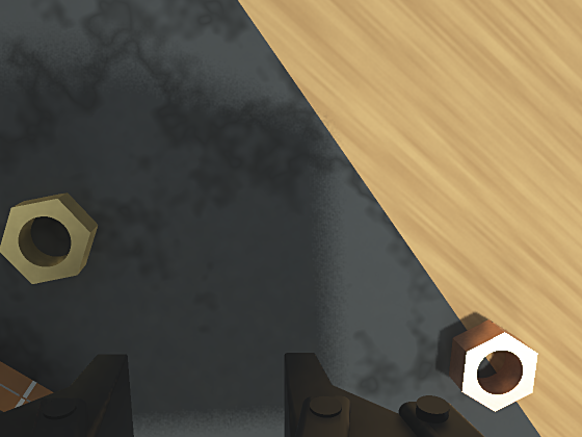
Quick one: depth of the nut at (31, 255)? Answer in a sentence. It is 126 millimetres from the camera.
The range from the camera to the nut at (31, 255) is 126 millimetres.
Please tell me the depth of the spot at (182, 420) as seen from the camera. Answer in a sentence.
The depth of the spot at (182, 420) is 142 millimetres.
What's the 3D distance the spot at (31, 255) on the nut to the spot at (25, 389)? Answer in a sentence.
The spot at (31, 255) on the nut and the spot at (25, 389) are 29 millimetres apart.
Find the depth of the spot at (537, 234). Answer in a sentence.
The spot at (537, 234) is at a depth of 143 millimetres.
